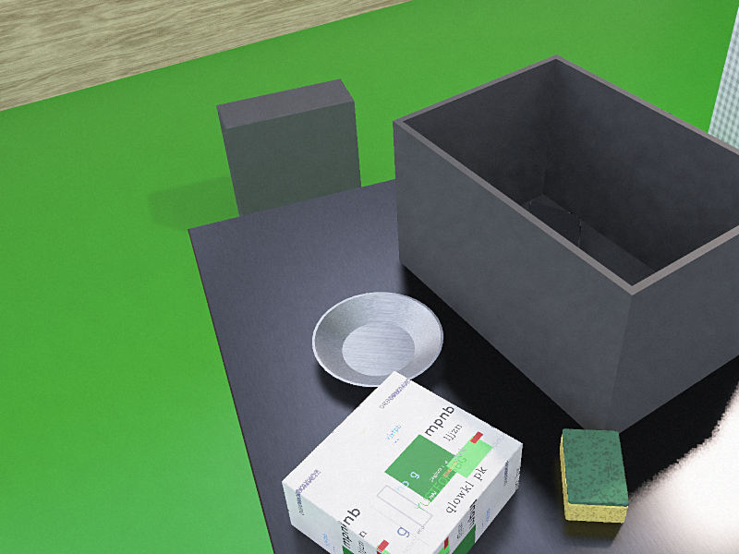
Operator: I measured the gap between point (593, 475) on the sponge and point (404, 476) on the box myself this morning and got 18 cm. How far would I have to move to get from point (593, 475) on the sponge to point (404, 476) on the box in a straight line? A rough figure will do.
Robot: 18 cm
